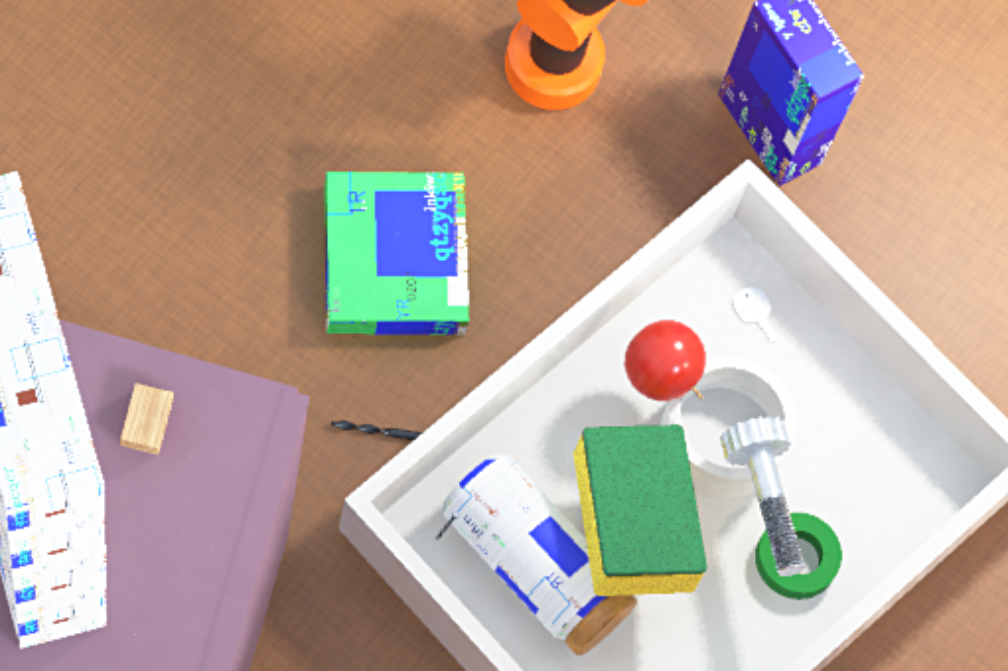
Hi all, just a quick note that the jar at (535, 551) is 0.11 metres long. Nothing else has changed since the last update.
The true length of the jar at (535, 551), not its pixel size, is 0.11 metres.
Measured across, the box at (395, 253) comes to 0.08 metres.
